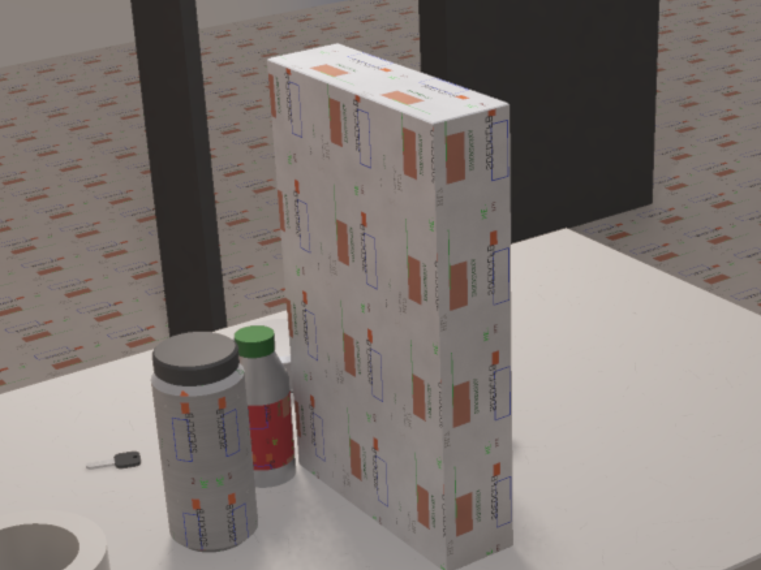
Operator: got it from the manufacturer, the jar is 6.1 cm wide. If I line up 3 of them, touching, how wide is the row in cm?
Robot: 18.3 cm.
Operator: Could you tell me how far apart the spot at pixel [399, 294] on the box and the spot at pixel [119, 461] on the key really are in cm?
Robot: About 32.3 cm.
